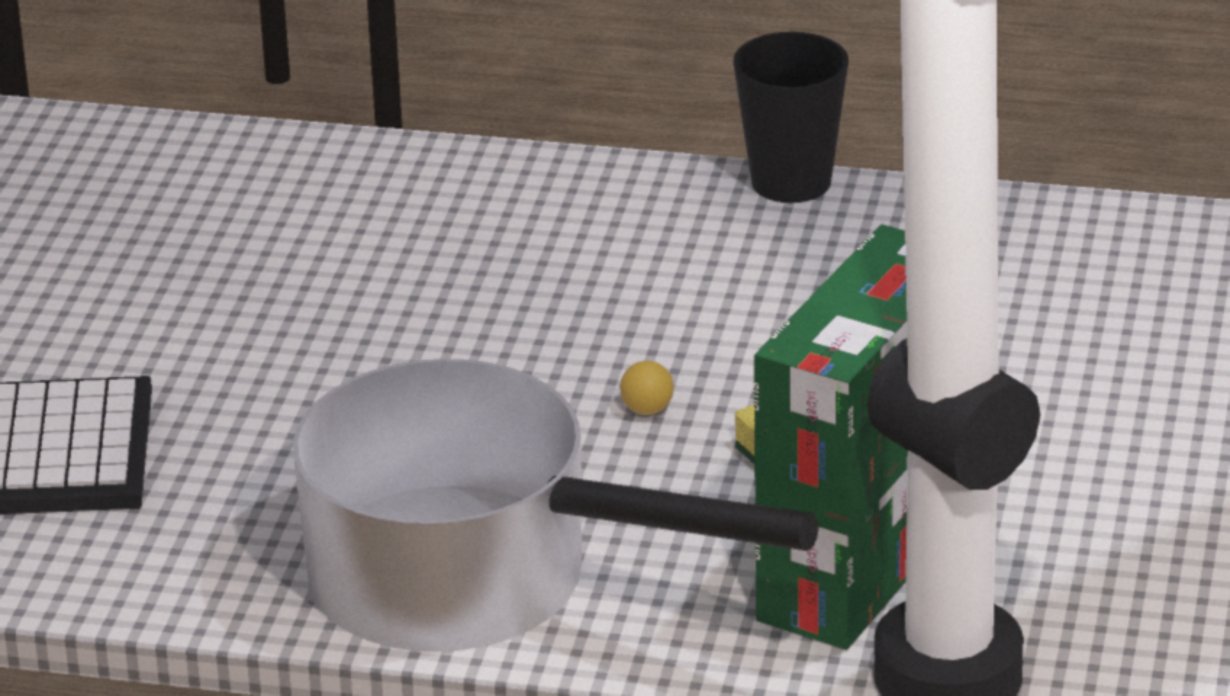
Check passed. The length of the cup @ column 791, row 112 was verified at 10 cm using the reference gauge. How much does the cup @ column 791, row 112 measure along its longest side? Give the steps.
Real size = 10.0 cm (your figure)
Answer: 10.0 cm
